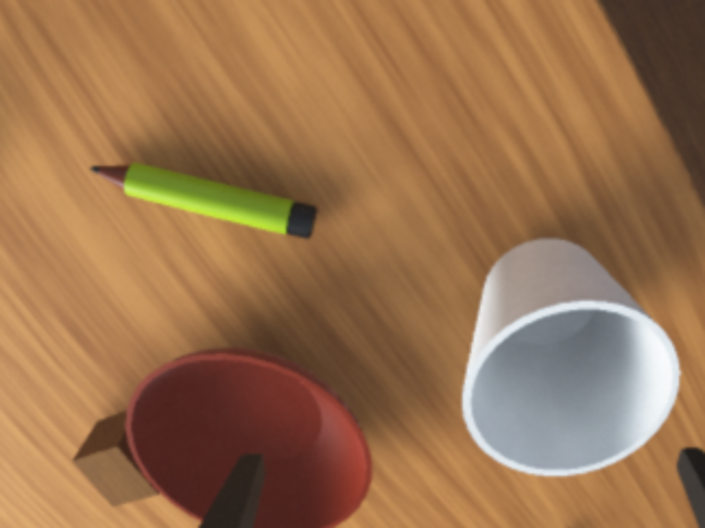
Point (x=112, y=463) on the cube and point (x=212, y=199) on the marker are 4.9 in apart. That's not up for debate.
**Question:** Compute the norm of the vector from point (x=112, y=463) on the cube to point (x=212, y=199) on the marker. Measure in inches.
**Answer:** 4.9 in

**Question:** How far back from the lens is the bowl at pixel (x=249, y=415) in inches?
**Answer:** 10.8 in

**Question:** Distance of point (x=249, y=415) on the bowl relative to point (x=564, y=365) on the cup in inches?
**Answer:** 5 in

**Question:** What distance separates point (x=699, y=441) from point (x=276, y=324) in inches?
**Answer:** 7.3 in

